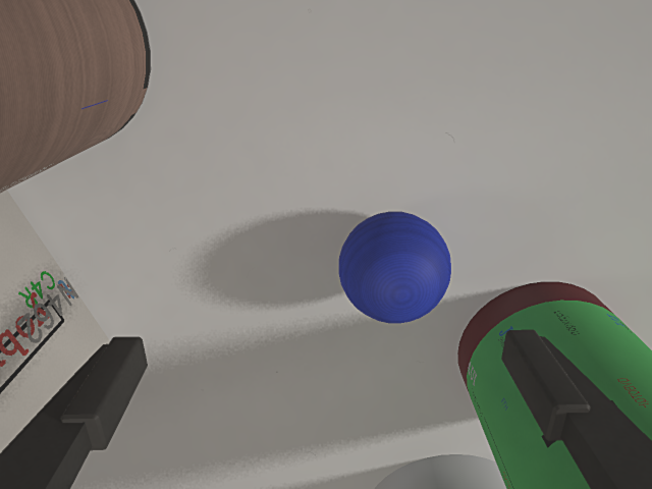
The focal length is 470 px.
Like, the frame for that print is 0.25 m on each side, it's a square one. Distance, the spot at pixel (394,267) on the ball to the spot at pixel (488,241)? 0.058 m
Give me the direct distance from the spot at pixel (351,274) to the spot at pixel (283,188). 0.045 m
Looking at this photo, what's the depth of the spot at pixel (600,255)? 0.19 m
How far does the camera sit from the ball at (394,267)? 0.149 m
